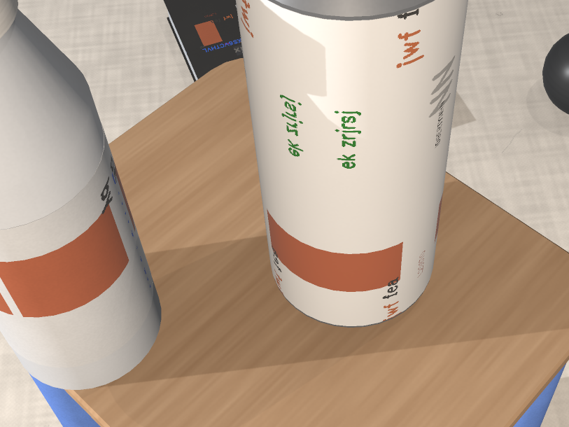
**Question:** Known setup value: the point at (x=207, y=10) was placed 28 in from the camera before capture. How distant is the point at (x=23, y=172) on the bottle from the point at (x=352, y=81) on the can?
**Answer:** Approximately 3 in.

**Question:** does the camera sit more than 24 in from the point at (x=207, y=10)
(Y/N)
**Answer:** Y.

